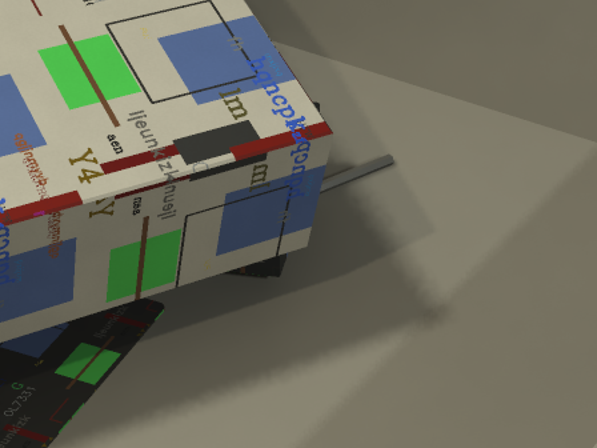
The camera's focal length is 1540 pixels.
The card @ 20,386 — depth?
18.9 in.
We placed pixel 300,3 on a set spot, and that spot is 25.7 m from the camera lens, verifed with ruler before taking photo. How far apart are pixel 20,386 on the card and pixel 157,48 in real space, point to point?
4.4 in.
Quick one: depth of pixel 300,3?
It looks closer to 25.7 in, so I'd double-check that 25.7 m.
